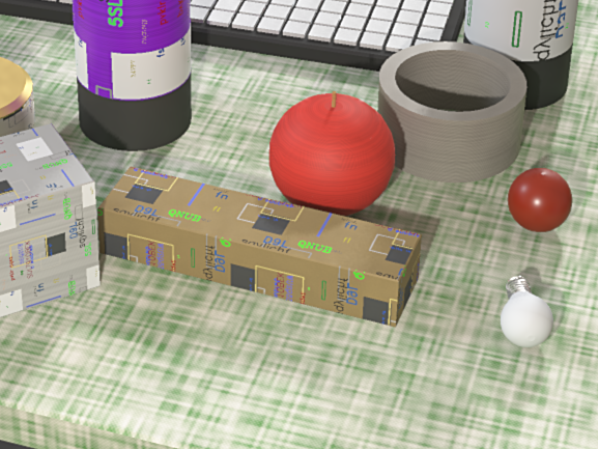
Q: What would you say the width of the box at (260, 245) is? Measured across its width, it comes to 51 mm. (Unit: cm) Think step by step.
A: Physical size = 5.1 cm, as given
No estimate is needed, so the answer is 5.1 cm.
